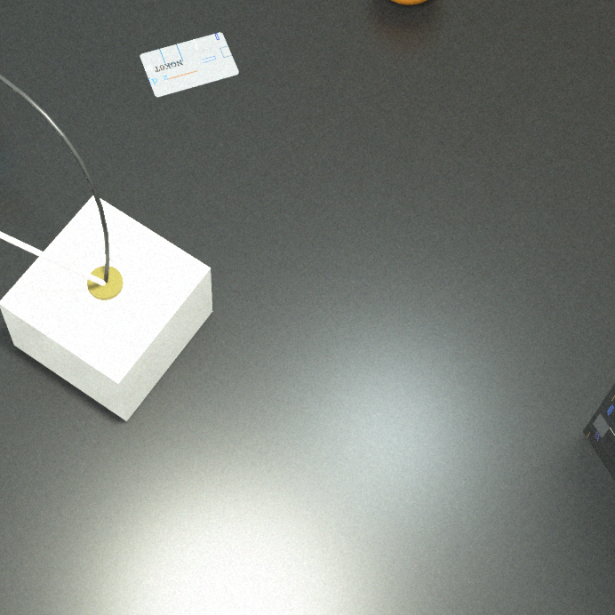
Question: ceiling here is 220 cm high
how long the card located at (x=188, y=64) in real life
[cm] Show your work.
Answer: Distance from the camera ≈ 129.1 cm
Endpoints: (147, 76), (230, 52)
Apparent span = sqrt((230 - 147)^2 + (76 - 52)^2) = 86 px
Focal length ≈ 1310 px
Actual span = distance from the camera * apparent span / focal length = 129.1 * 86 / 1310 = 8.5 cm
